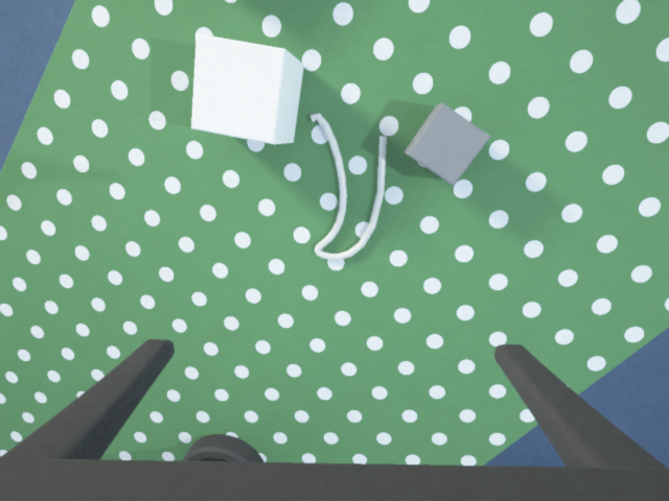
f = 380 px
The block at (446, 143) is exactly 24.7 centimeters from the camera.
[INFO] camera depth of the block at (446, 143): 24.7 centimeters
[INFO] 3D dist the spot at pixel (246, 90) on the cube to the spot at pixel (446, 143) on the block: 13.3 centimeters
